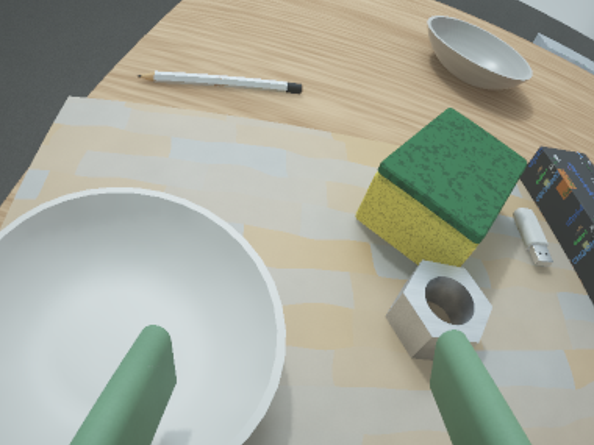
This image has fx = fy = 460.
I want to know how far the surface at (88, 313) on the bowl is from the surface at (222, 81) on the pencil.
17.4cm.
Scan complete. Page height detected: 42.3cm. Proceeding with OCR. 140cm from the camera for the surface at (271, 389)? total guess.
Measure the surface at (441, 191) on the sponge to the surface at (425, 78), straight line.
20cm.
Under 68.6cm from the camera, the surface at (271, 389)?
Yes.
